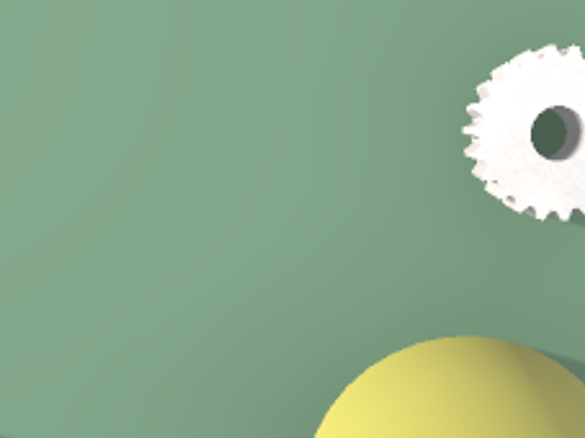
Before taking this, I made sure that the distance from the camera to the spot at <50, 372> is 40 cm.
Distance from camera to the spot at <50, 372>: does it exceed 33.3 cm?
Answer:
Yes.
